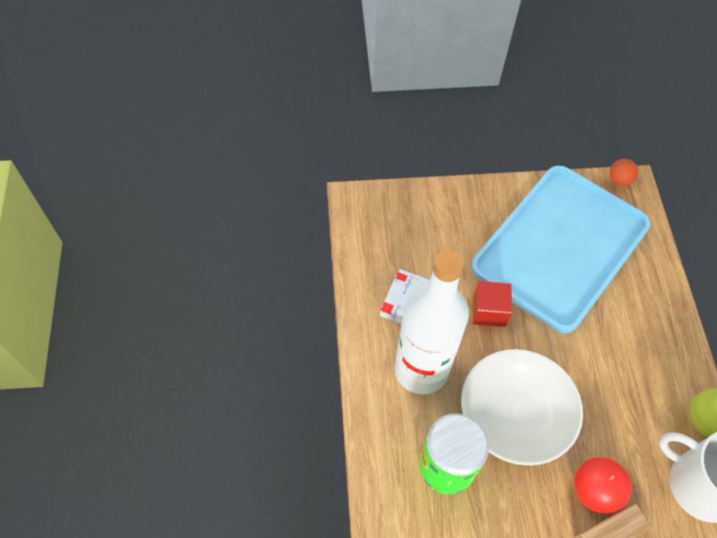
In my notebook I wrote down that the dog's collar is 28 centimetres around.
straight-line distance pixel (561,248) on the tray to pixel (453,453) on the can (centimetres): 41.6
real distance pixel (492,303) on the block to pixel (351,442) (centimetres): 27.5
